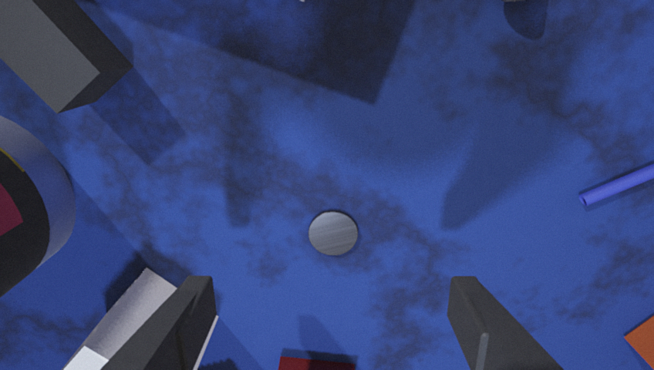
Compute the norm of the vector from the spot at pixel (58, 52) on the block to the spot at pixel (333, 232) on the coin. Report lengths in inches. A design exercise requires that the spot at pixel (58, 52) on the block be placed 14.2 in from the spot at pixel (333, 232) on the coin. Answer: About 4.1 in.
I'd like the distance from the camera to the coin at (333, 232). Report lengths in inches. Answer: Approximately 5.9 in.
